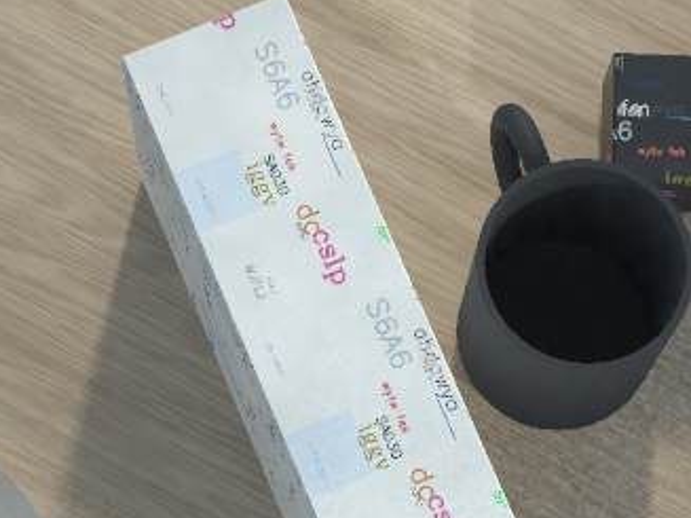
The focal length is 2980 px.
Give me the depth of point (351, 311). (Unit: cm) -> 97.8 centimetres.
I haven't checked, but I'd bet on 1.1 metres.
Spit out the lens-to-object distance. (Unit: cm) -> 97.8 centimetres.
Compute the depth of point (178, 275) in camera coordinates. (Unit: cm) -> 114.2 centimetres.
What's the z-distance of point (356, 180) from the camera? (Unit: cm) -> 98.8 centimetres.
